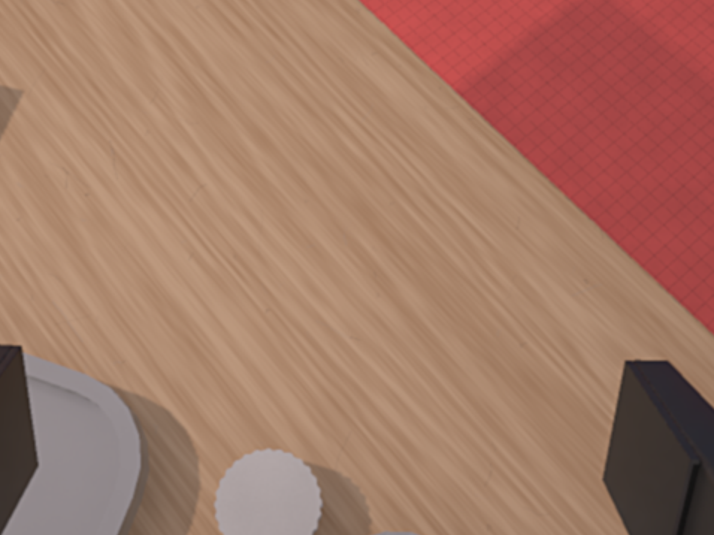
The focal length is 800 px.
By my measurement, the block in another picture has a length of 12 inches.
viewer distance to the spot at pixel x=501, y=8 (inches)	46
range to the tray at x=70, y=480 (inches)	12
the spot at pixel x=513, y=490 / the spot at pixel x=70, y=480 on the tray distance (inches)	7
